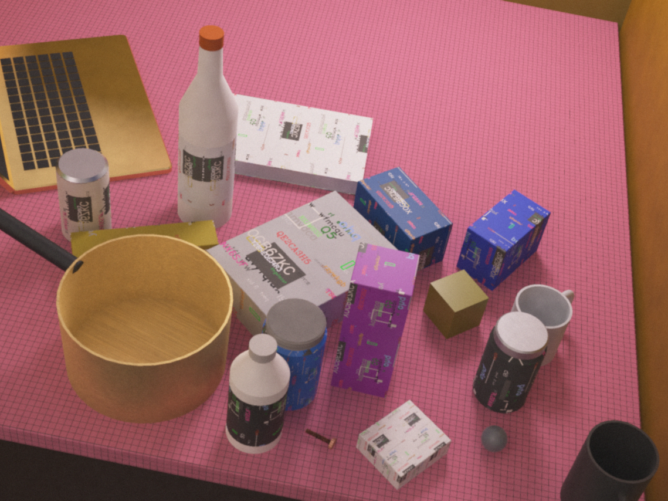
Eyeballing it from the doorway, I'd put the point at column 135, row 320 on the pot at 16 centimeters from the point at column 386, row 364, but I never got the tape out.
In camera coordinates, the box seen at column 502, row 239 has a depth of 139.7 centimeters.
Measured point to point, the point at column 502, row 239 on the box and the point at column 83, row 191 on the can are 55 centimeters apart.
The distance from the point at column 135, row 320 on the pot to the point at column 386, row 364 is 32.8 centimeters.
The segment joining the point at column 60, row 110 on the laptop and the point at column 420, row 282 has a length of 60.2 centimeters.
